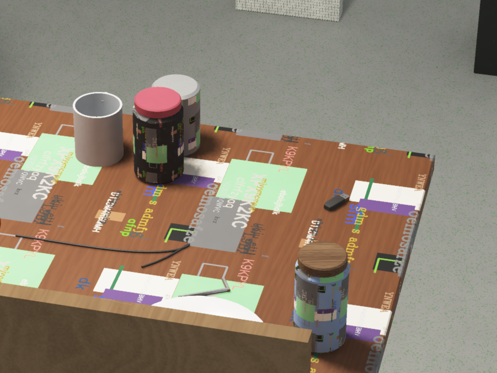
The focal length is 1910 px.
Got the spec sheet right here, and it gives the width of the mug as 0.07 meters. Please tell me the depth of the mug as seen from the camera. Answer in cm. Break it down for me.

True size = 7.0 cm, as given
Edge pixels: (74, 130), (122, 128)
Size in pixels = sqrt((122 - 74)**2 + (130 - 128)**2) = 48 px
Depth = focal length * true size / size in pixels = 1910 * 7.0 / 48 = 278.5 cm
